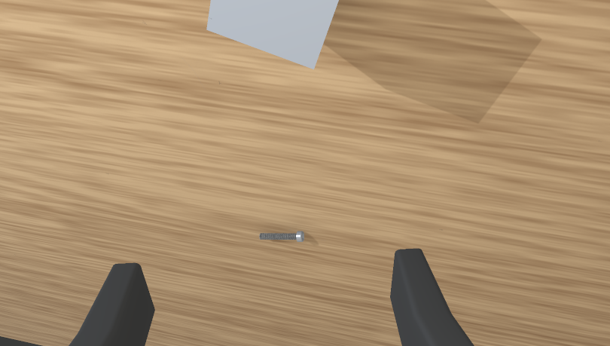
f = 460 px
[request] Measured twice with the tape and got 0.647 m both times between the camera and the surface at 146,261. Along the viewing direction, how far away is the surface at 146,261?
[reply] 0.647 m.
